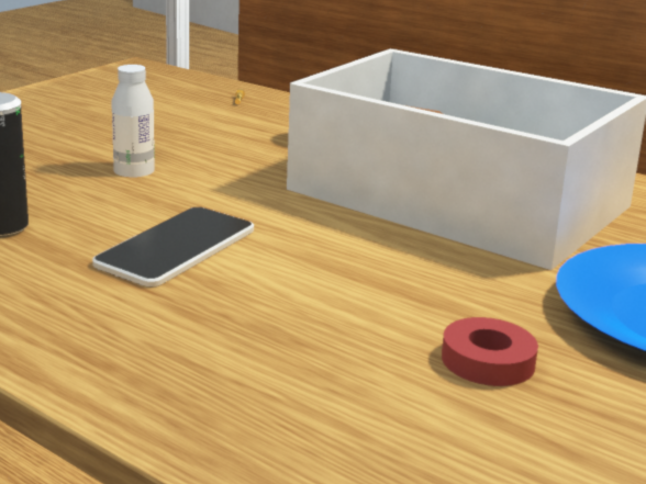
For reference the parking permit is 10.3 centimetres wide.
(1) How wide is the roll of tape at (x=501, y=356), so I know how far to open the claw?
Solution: 6.7 centimetres
